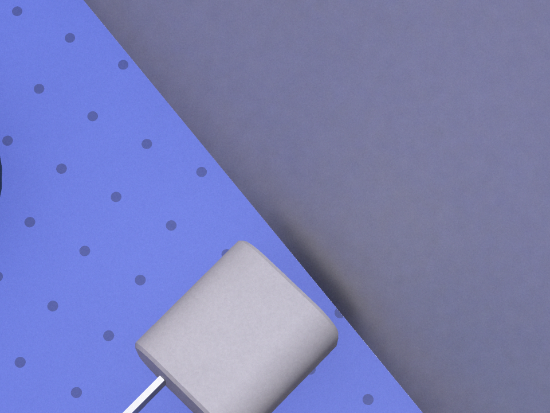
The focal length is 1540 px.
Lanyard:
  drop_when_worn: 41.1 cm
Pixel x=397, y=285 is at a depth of 29.6 cm.
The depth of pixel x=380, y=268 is 29.8 cm.
